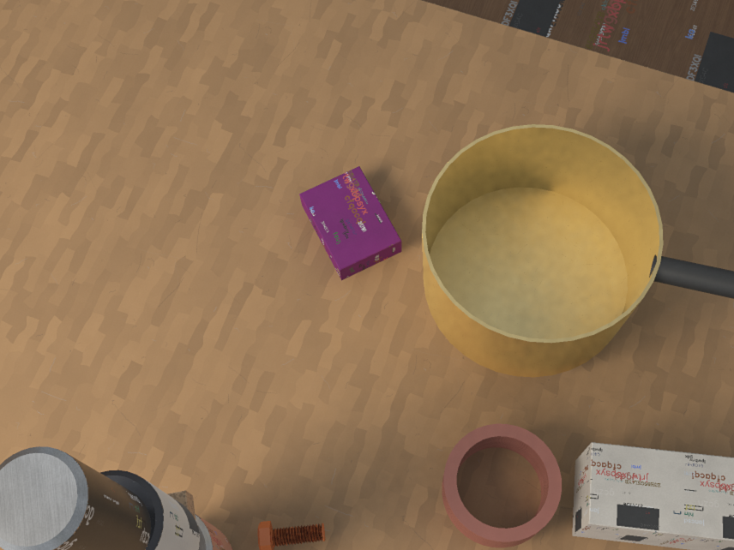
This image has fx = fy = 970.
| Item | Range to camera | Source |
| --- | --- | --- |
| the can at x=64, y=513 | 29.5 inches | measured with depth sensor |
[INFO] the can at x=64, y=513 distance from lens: 29.5 inches
